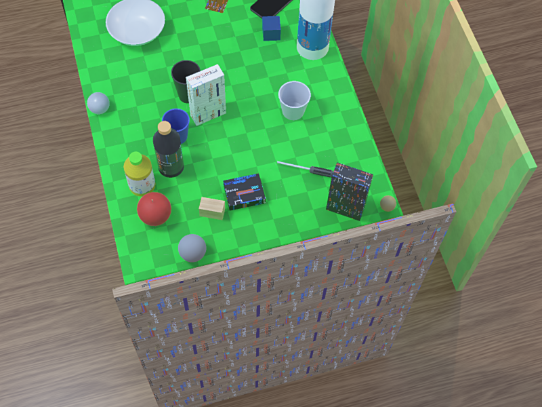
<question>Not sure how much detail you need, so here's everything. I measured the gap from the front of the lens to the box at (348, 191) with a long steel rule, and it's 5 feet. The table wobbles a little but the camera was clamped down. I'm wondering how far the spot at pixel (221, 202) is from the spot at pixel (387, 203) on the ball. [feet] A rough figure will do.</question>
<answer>About 1 foot.</answer>
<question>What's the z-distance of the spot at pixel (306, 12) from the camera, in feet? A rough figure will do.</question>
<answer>About 5 feet.</answer>
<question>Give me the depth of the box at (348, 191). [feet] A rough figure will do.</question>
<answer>5 feet.</answer>
